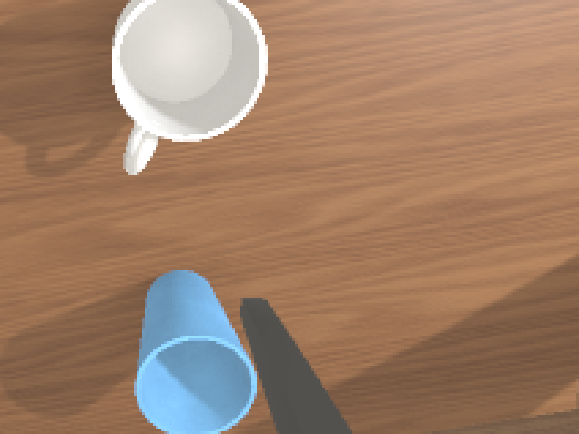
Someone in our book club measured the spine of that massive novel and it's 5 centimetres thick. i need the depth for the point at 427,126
48.1 centimetres

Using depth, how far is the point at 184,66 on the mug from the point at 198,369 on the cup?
20.9 centimetres

